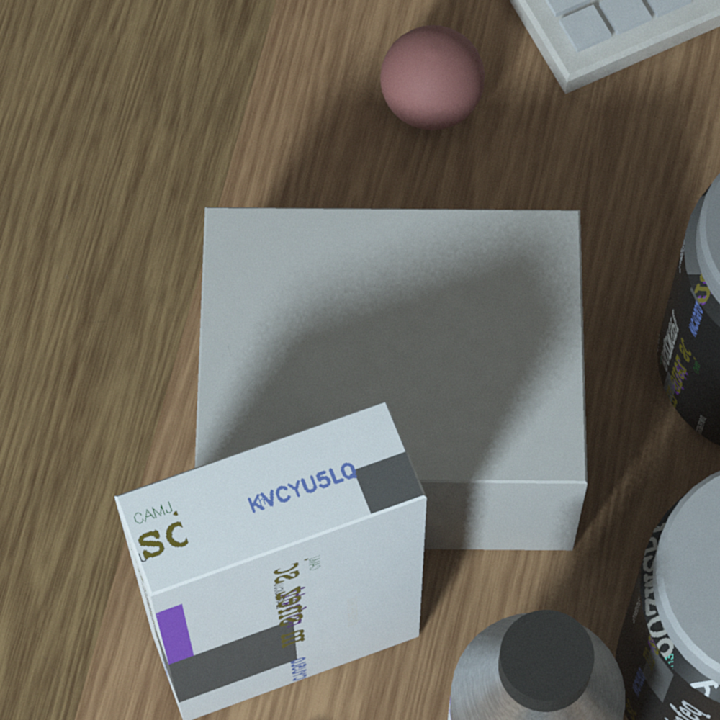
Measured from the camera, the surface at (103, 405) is 166.1 centimetres away.
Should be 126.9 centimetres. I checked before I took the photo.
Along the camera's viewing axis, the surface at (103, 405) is 126.9 centimetres out.
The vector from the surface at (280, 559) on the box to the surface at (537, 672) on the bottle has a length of 7 centimetres.
